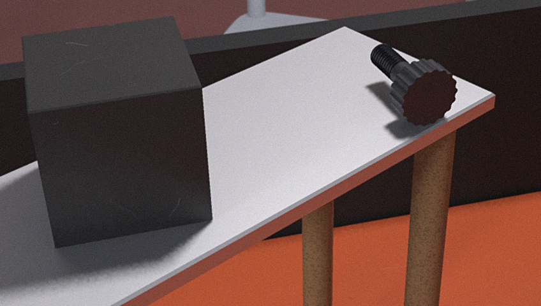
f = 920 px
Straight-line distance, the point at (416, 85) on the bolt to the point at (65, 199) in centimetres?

Estimated: 13.5 centimetres.

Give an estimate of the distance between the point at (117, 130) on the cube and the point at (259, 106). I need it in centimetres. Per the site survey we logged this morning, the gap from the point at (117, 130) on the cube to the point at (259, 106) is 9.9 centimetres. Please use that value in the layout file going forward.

Based on your figure, 9.9 centimetres.

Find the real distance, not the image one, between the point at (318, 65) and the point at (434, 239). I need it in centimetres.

Straight line: 8.9 centimetres.

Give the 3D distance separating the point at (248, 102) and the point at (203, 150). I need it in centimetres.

I get 8.3 centimetres.

